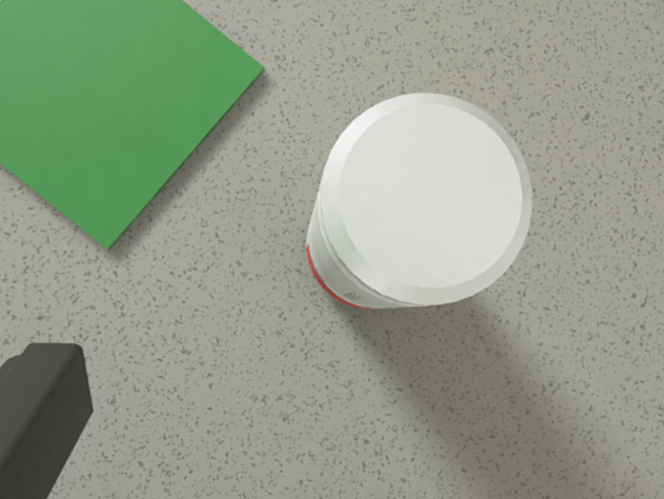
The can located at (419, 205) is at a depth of 171 mm.
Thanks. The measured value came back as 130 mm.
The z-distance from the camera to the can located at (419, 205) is 130 mm.
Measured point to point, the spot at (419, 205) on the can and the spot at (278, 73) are 121 mm apart.
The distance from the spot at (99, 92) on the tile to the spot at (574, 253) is 163 mm.
